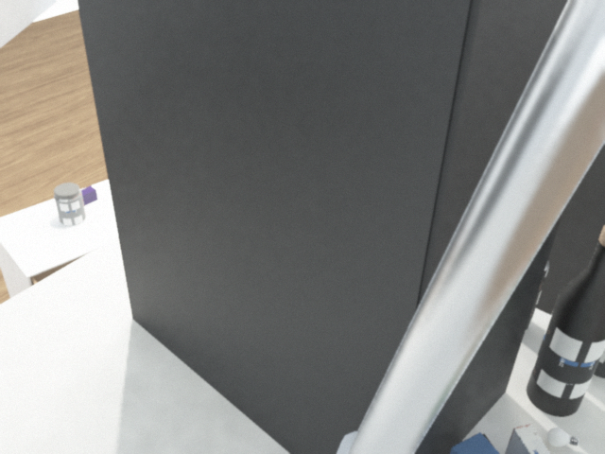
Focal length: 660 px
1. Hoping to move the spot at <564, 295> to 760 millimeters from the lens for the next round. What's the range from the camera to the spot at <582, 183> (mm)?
1315 millimeters
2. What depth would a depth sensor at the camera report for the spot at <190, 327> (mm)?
924 millimeters
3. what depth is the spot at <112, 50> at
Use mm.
754 millimeters
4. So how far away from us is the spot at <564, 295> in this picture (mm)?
847 millimeters
